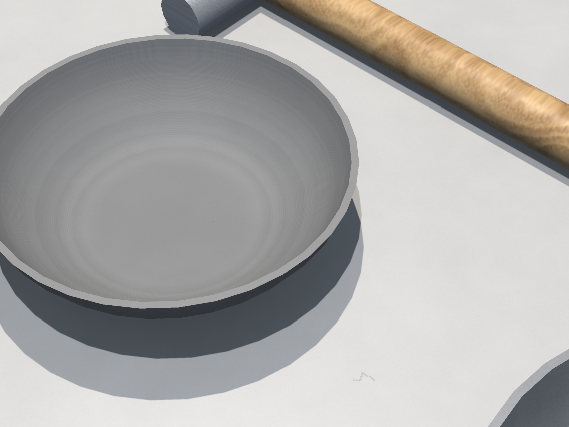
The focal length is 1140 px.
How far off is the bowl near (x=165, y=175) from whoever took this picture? 49.8cm
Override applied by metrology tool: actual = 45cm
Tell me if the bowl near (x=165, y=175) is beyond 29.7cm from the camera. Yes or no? yes
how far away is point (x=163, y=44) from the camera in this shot 45.7cm
